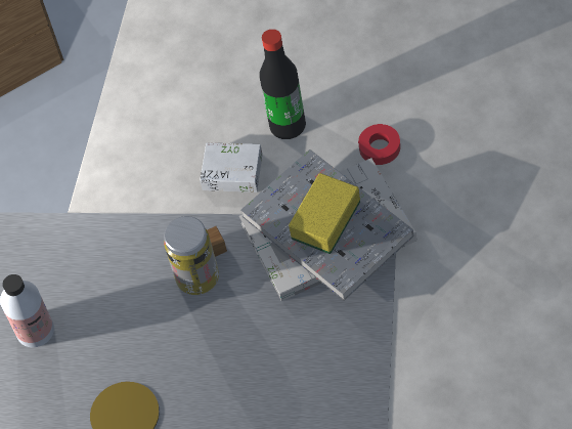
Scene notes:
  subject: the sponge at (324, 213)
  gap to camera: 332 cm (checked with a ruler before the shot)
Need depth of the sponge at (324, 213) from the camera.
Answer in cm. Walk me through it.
Distance: about 332.0 cm (as stated)
Answer: 332.0 cm
